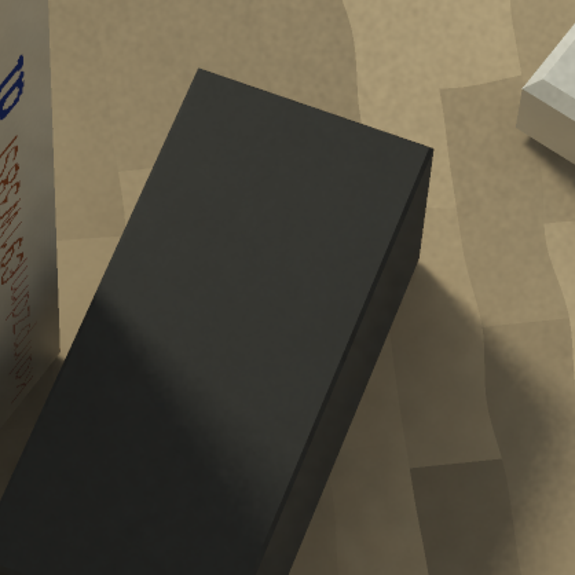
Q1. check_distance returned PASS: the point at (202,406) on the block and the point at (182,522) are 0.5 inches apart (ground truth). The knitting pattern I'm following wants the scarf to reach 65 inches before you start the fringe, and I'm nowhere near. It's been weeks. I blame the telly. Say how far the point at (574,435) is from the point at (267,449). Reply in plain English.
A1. 1.7 inches

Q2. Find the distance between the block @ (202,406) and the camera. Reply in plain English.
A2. It's 15.4 inches away.

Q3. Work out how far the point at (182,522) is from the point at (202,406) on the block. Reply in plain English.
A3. 0.5 inches, going by the figure you gave.

